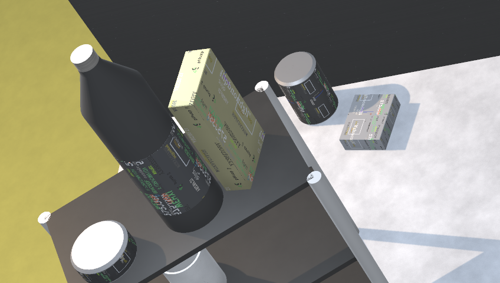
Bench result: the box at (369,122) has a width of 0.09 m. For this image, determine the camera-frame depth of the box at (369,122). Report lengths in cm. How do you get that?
Real span = 9.0 cm (as stated)
Edge pixels: (348, 114), (392, 129)
Span in pixels = √((392 - 348)² + (129 - 114)²) = 46 px
Focal length ≈ 1500 px
Distance = focal length × real span / span in pixels = 1500 × 9.0 / 46 = 293.5 cm
